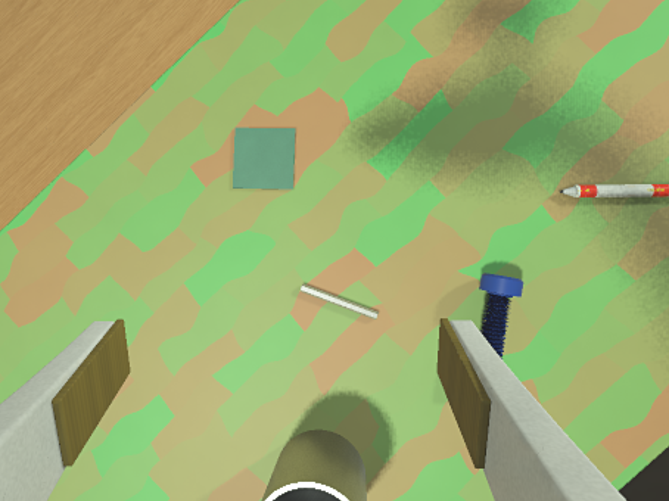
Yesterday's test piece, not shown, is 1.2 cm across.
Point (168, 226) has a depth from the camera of 44 cm.
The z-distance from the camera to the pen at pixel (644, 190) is 41 cm.
